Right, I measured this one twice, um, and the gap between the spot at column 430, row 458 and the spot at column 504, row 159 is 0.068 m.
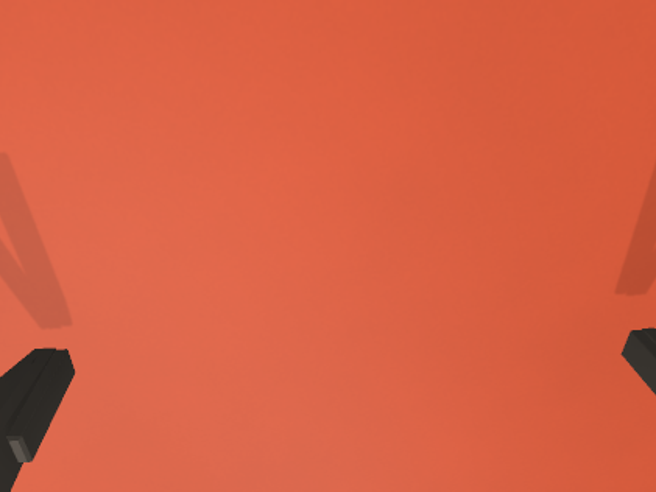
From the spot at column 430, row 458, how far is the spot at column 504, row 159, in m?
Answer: 0.068 m
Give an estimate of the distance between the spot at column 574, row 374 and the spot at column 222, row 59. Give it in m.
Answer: About 0.089 m
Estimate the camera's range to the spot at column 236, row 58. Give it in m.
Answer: About 0.075 m
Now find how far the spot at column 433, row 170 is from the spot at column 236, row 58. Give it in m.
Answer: About 0.034 m
